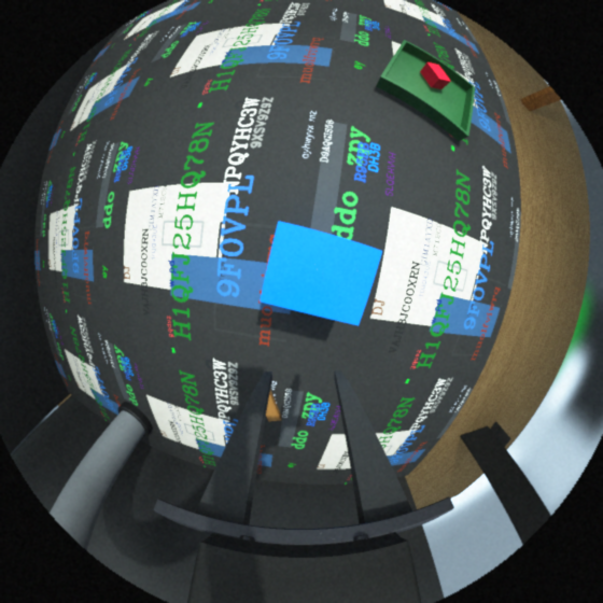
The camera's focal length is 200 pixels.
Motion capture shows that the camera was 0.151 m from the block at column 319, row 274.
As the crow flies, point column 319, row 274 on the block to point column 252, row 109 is 0.224 m.
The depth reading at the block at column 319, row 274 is 0.151 m.
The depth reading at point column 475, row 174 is 0.178 m.
